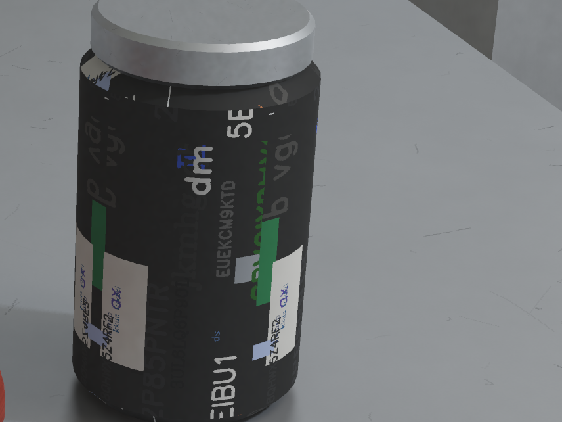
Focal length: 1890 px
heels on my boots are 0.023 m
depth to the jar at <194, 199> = 0.6 m
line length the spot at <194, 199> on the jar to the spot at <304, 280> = 0.067 m
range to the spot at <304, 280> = 0.649 m
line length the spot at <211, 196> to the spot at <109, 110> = 0.042 m
